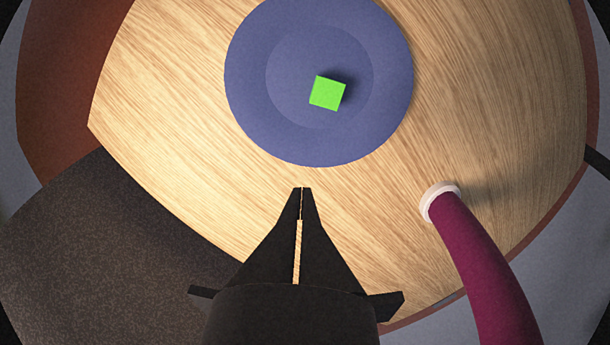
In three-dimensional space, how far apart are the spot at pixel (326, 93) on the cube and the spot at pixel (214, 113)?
approx. 165 millimetres
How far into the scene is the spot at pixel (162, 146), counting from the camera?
approx. 295 millimetres
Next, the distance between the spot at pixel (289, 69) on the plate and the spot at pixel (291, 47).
approx. 30 millimetres
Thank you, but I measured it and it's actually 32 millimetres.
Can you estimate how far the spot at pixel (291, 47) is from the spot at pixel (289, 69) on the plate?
32 millimetres
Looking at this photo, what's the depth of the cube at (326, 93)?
approx. 238 millimetres
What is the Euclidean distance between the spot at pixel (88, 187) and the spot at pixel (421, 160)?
approx. 776 millimetres
